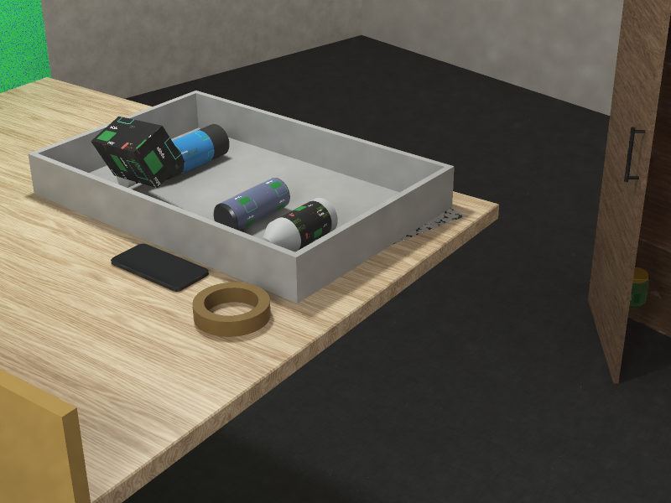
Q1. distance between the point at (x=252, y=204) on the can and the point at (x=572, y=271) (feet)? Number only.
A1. 6.7

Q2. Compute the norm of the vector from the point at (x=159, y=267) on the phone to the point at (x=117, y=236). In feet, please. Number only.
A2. 0.5

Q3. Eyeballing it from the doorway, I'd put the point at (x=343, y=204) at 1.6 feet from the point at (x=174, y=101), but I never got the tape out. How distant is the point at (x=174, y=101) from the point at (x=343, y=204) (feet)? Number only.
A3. 1.5

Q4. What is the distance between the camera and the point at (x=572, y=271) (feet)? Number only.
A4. 11.6

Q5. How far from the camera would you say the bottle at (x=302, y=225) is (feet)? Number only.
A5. 5.4

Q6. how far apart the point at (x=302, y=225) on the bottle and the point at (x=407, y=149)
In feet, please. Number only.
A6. 9.3

